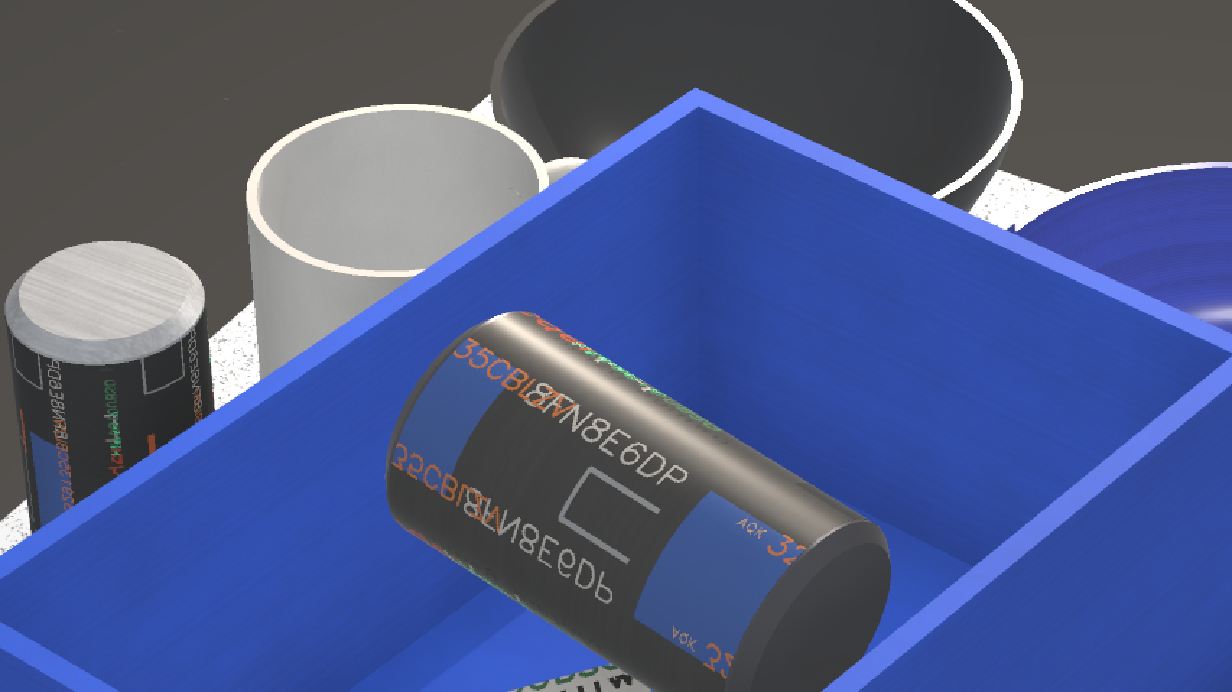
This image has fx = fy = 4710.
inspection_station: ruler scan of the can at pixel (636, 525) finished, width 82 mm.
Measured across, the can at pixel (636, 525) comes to 82 mm.
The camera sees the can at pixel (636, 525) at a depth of 1484 mm.
